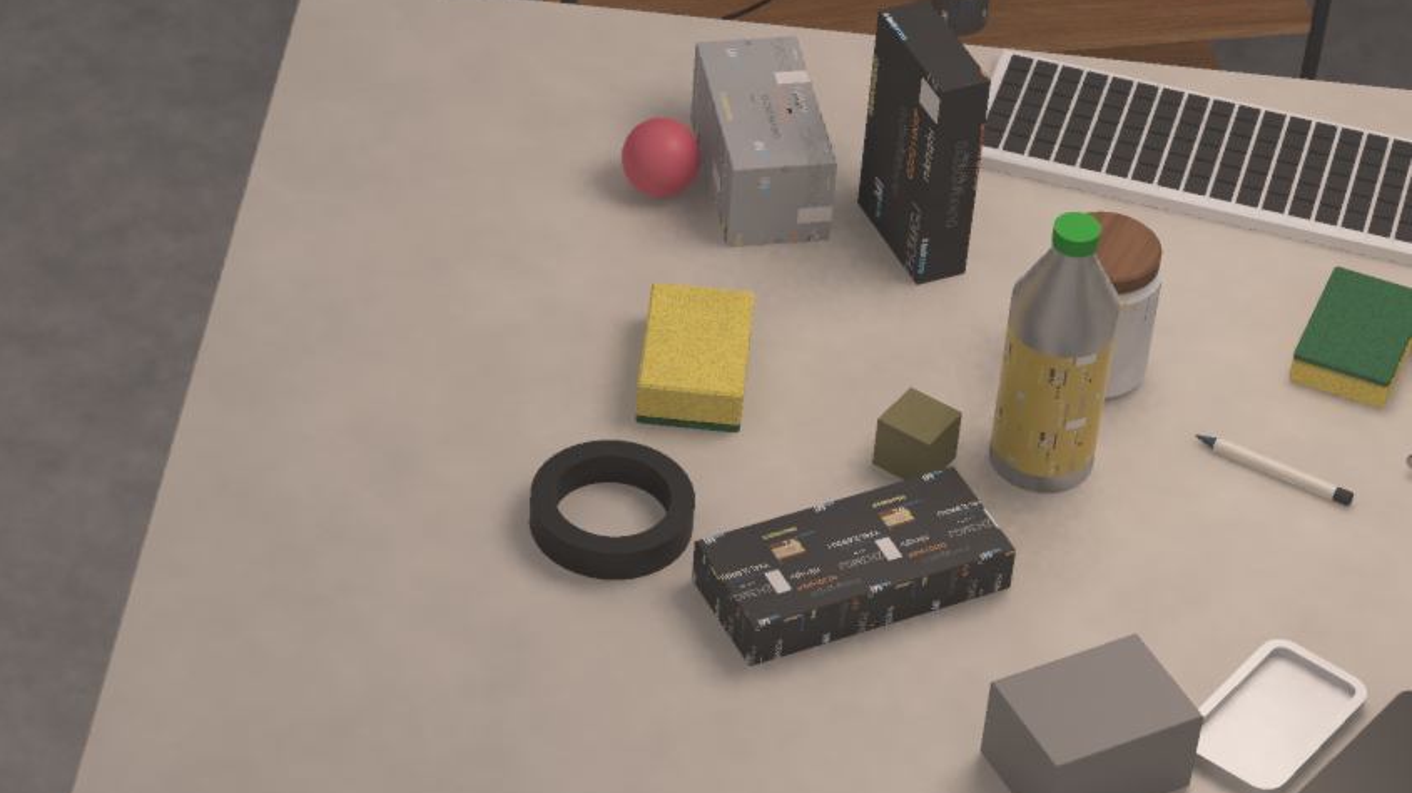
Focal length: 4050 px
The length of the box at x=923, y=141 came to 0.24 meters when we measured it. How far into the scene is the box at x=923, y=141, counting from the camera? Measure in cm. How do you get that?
Actual span = 24.0 cm (given)
Endpoints: (909, 275), (938, 14)
Span in pixels = sqrt((938 - 909)^2 + (275 - 14)^2) = 263 px
Depth = focal length * actual span / span in pixels = 4050 * 24.0 / 263 = 369.6 cm
